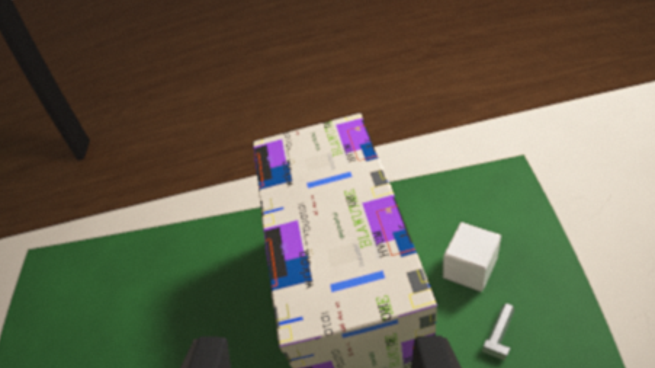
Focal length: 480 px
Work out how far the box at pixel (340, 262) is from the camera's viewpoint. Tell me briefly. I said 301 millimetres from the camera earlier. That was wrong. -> Roughly 241 millimetres from the viewpoint.
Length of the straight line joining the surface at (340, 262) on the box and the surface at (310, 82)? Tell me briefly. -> About 1521 millimetres apart.
